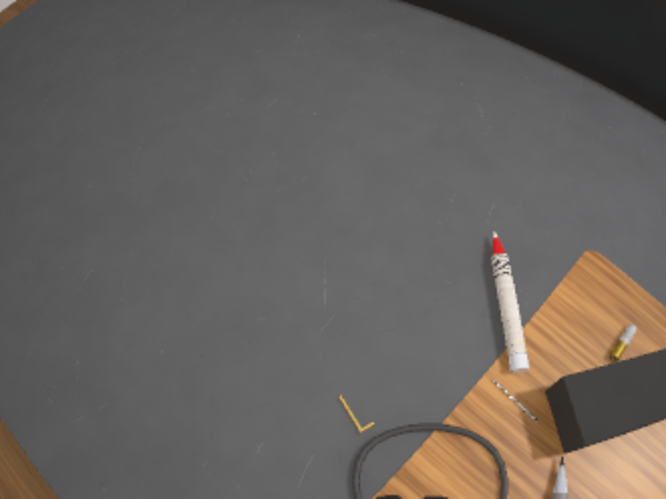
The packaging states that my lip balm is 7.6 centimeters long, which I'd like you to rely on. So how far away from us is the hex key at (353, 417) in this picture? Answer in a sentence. It's roughly 36.2 centimeters from the lens.
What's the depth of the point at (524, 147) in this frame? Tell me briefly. Estimated at 52.4 centimeters.
